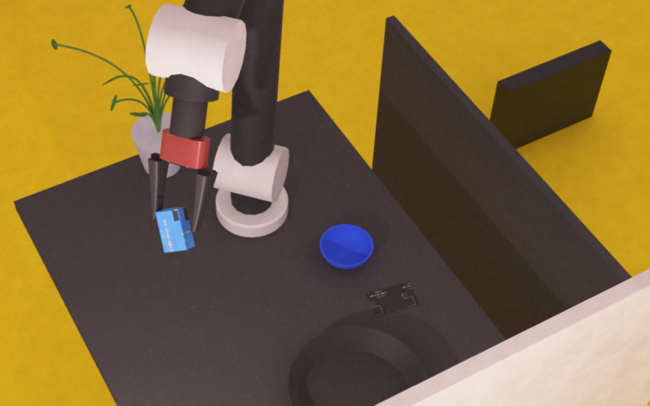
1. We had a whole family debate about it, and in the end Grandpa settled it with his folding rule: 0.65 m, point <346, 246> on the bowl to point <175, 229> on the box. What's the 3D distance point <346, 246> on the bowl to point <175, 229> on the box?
0.65 m
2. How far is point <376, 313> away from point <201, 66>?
0.83 m
